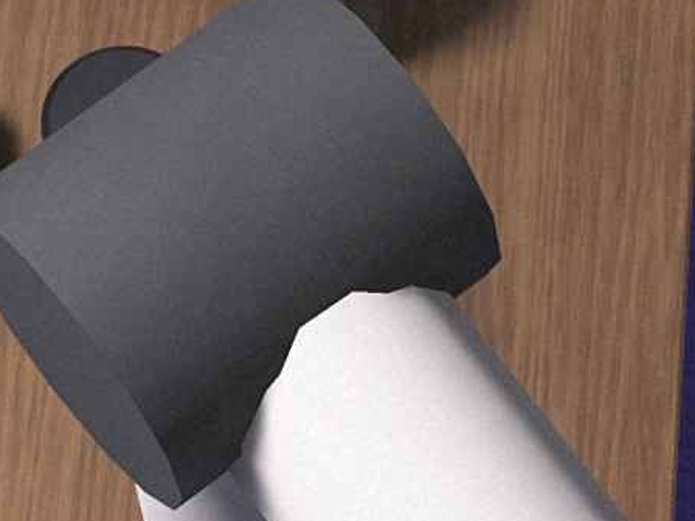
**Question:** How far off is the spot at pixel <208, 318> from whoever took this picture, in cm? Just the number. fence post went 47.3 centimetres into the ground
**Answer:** 95.8

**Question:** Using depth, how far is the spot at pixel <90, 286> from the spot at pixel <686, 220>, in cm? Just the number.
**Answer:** 85.5

